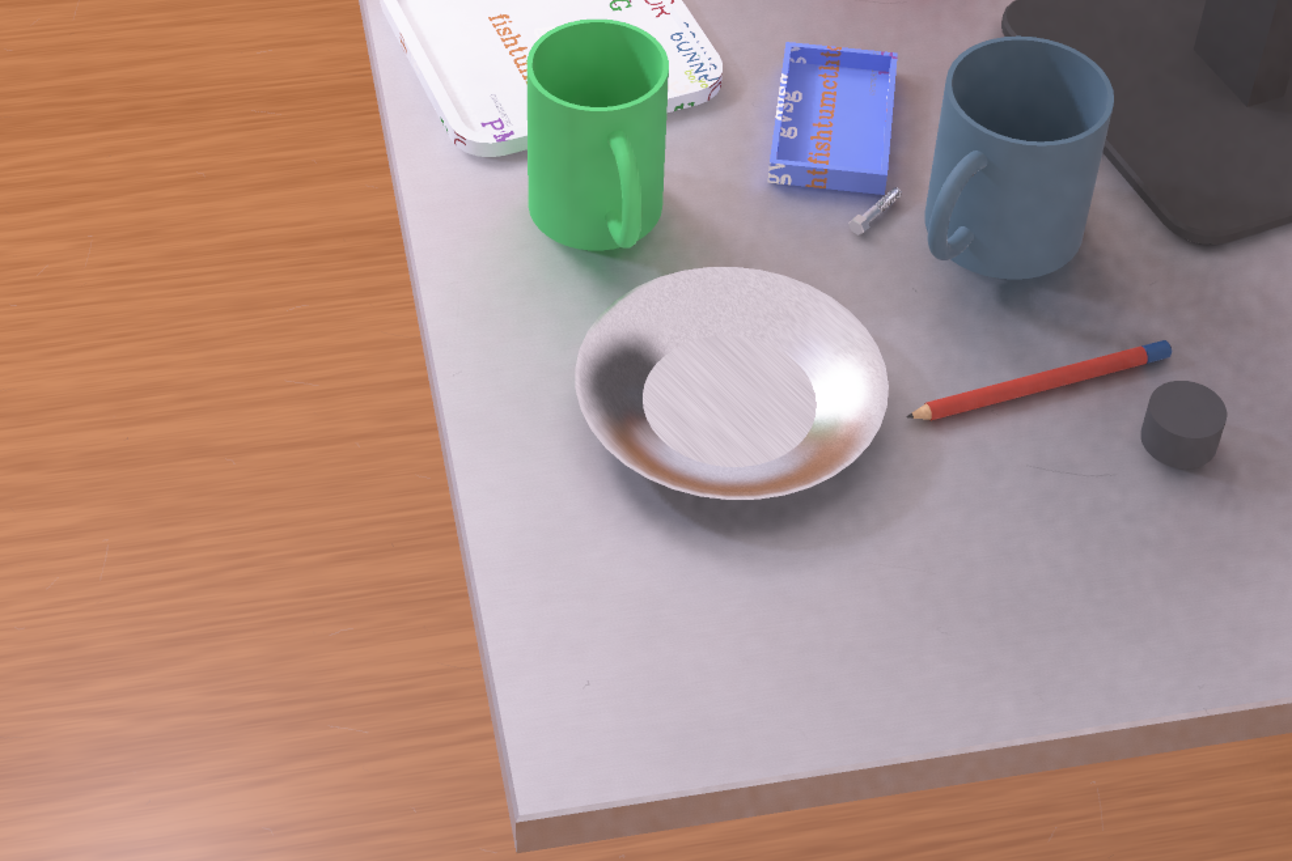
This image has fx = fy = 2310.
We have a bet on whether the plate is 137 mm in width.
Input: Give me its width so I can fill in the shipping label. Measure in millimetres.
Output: 156 mm wide.
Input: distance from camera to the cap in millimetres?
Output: I'd say 1133 mm.
